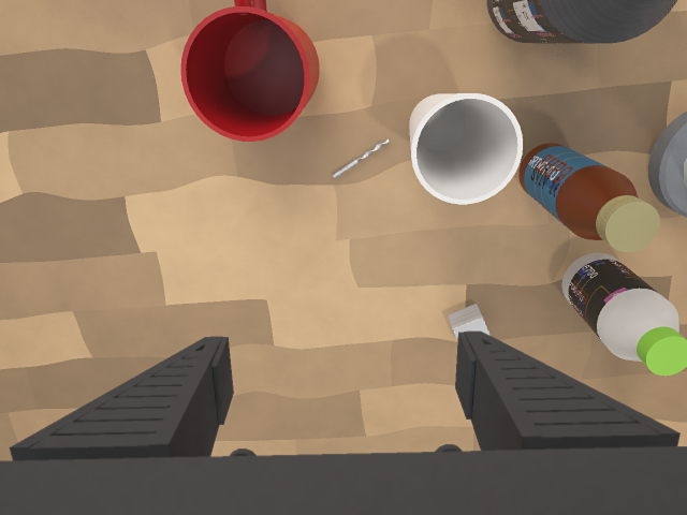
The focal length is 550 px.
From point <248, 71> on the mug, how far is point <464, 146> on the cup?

I'd say 171 mm.

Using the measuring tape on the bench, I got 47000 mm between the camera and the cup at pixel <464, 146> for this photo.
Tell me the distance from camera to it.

That 47000 mm doesn't fit this picture. I'd estimate 412 mm.

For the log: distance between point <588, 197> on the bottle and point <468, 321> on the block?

Roughly 165 mm in a straight line.

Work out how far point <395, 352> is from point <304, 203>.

Just about 162 mm.

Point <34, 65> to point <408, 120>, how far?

It comes to 287 mm.

